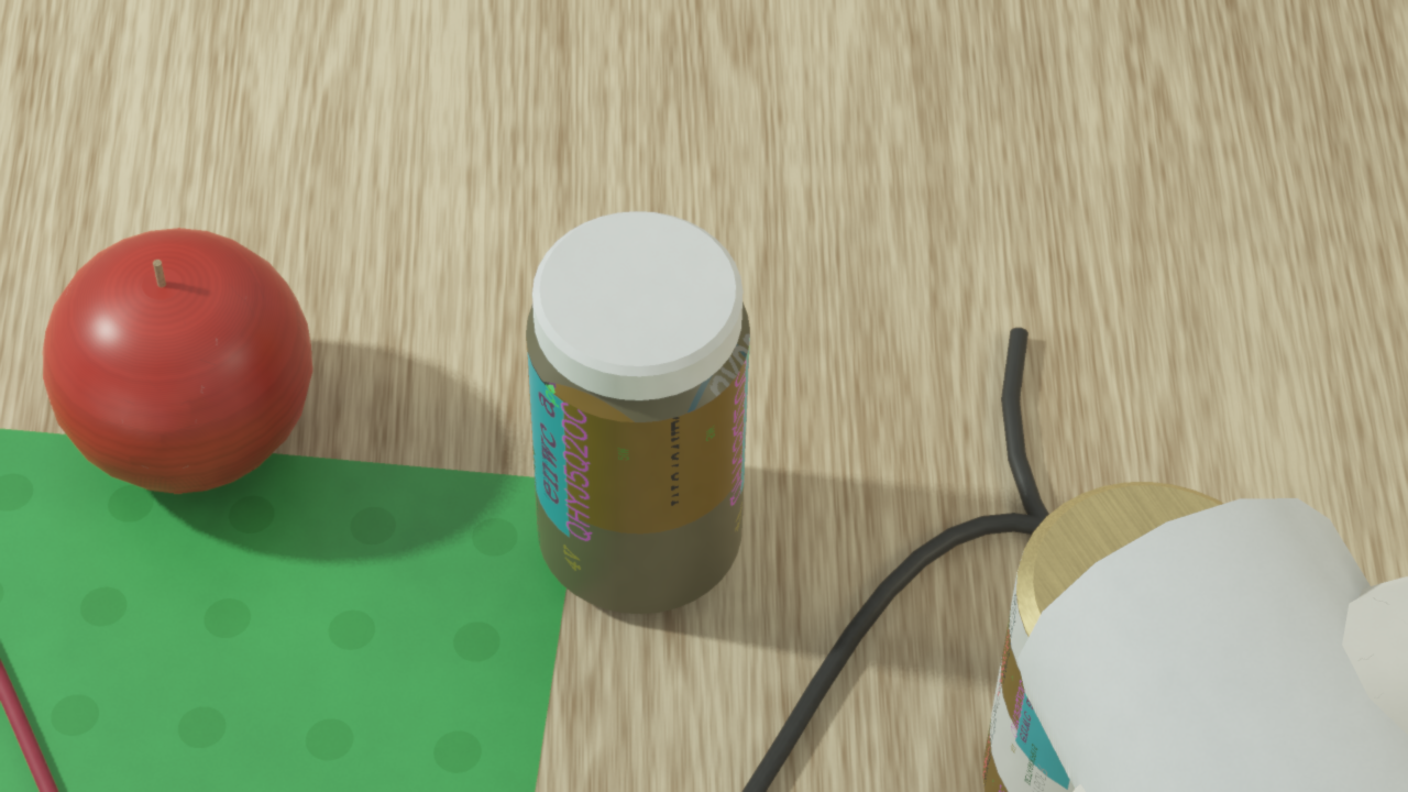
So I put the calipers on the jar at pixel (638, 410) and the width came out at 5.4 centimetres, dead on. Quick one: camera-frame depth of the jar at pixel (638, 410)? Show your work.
Actual size ≈ 5.4 cm (as stated)
Edges: (530, 412), (746, 412)
Size in pixels = 746 - 530 = 216 px
Focal length ≈ 2940 px
Depth = focal length * actual size / size in pixels = 2940 * 5.4 / 216 = 73.5 cm
